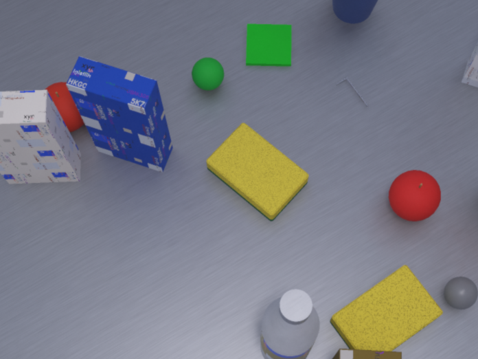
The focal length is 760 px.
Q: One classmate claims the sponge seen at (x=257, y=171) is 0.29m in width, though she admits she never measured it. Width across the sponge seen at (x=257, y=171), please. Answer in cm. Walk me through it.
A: Depth ≈ 95.6 cm
Edges: (237, 194), (276, 148)
Size in pixels = √((276 - 237)² + (194 - 148)²) = 60 px
True size = depth · size in pixels / focal length = 95.6 · 60 / 760 = 7.5 cm
